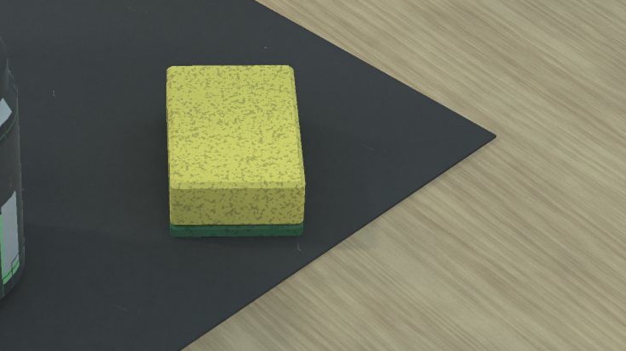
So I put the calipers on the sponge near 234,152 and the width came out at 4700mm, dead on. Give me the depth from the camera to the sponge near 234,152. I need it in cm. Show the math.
4700mm can't be right, so I'll go by the picture.
Actual size ≈ 5.9 cm
Opposite edges: (168, 152), (301, 150)
Size in the image = √((301 − 168)² + (152 − 150)²) = 133 px
Focal length ≈ 2310 px
Distance = focal length × actual size ÷ size in the image = 2310 × 5.9 ÷ 133 = 102.5 cm
